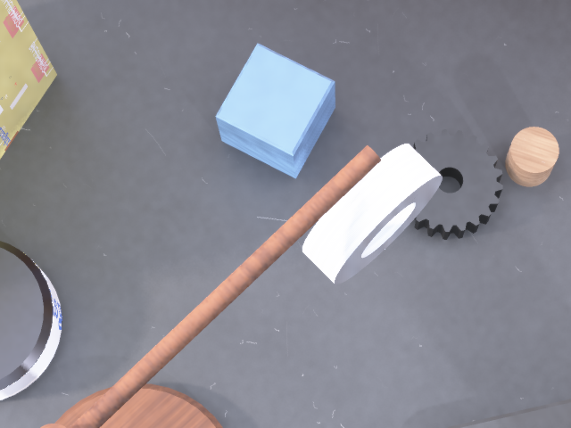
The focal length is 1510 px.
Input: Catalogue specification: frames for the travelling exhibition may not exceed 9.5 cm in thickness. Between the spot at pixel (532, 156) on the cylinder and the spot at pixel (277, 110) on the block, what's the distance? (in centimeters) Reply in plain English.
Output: Just about 14 cm.
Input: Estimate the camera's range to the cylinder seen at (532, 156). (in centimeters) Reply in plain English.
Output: Approximately 80.9 cm.
